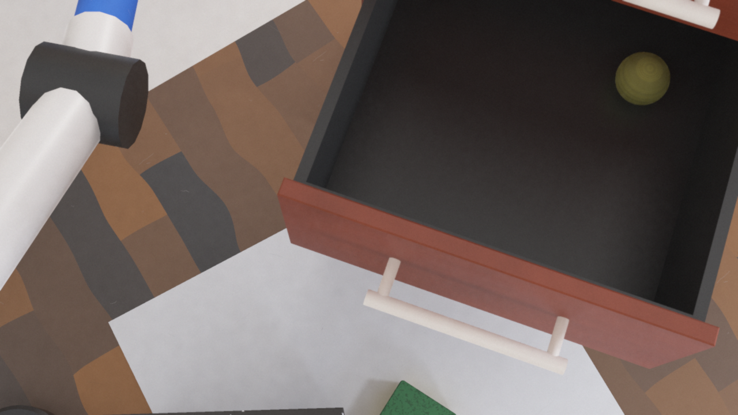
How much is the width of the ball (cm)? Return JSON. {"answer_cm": 3.9}
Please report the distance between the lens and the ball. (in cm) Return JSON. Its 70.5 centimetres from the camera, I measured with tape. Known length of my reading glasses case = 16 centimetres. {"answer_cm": 70.5}
